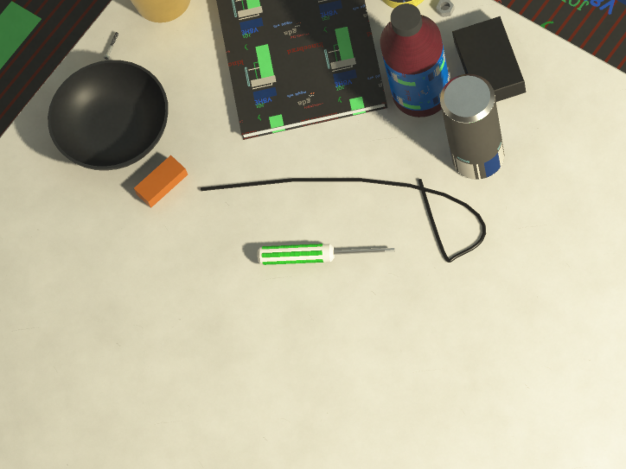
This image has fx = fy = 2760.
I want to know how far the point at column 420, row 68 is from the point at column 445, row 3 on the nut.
approx. 0.16 m
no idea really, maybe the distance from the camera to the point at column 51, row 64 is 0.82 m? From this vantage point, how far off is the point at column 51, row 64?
approx. 3.59 m
